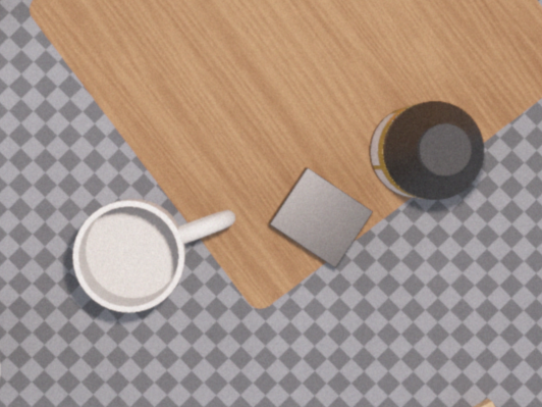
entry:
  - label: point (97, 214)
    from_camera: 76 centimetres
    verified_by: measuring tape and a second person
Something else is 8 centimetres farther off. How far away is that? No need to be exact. That comes to 84 centimetres.
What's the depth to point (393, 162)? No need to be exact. 74 centimetres from the camera.
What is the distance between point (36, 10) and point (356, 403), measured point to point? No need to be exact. It comes to 25 centimetres.
